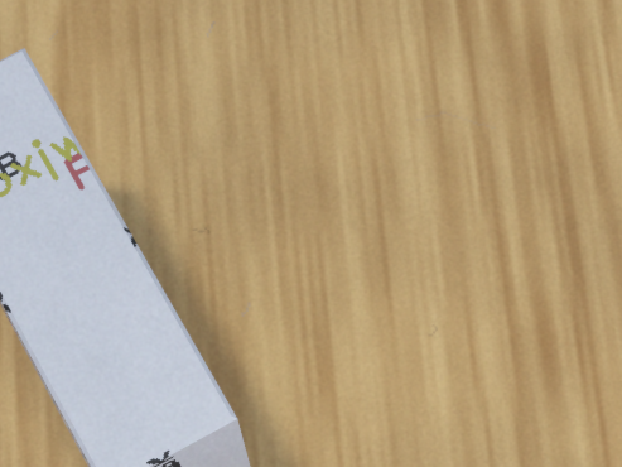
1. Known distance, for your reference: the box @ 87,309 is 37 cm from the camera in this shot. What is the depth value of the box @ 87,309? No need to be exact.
The camera is 37 cm from the box @ 87,309.
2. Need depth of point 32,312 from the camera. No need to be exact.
It's 37 cm away.
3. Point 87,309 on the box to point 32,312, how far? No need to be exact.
I get 1 cm.
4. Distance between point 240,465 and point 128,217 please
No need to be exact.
I get 8 cm.
